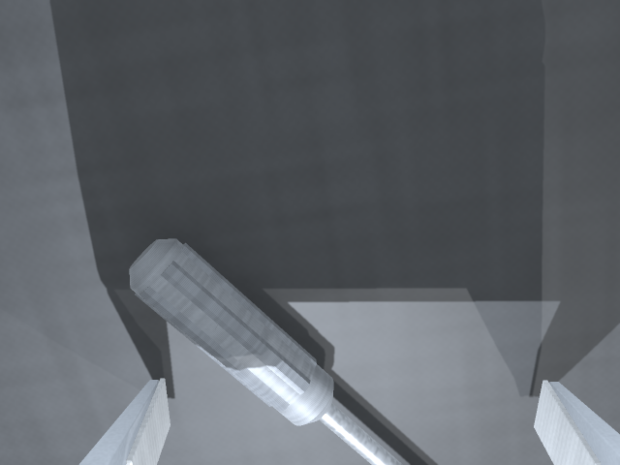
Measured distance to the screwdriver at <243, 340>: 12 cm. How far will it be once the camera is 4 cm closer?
8 cm
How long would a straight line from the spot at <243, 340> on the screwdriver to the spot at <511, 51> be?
8.4 cm
